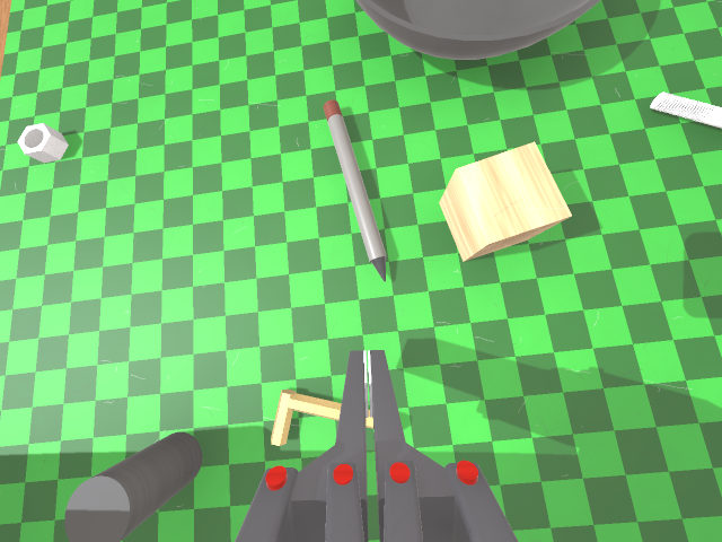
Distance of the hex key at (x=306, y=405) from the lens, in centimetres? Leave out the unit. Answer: 13.3
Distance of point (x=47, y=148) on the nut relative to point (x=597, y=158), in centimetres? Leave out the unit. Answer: 32.3
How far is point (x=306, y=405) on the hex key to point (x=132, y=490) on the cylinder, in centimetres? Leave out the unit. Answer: 6.8
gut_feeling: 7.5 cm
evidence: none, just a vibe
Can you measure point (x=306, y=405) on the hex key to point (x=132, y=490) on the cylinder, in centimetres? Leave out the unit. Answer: 6.8
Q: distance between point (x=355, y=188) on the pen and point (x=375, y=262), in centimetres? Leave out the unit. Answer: 4.2
